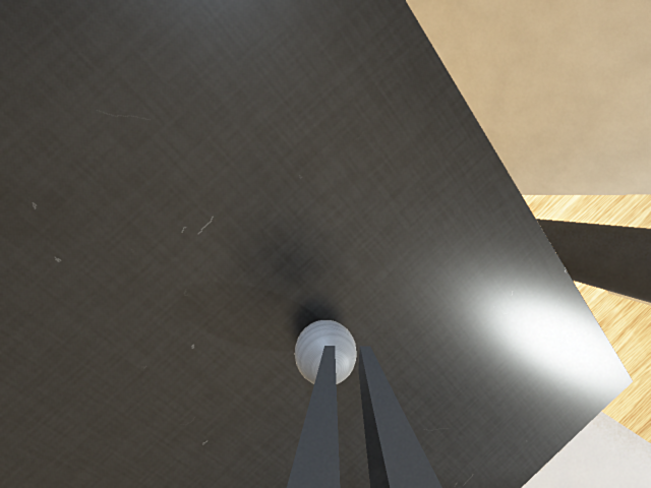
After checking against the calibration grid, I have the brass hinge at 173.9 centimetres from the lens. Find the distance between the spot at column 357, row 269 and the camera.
~20.2 centimetres
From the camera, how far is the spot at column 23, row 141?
~15 centimetres
